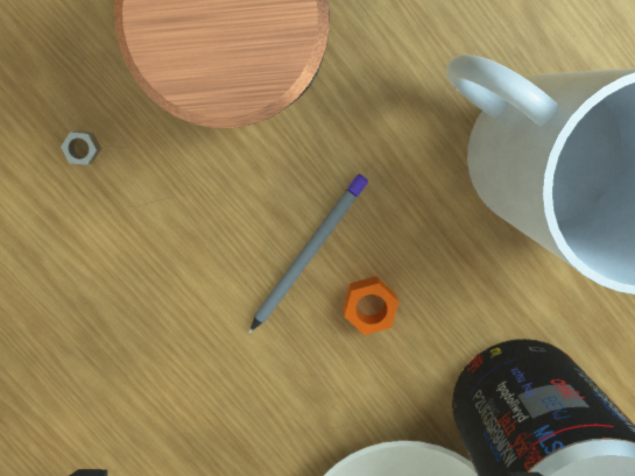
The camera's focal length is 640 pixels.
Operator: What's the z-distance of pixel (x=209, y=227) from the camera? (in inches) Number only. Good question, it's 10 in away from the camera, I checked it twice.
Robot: 10
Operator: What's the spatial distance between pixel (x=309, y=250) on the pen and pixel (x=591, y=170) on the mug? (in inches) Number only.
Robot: 4.4
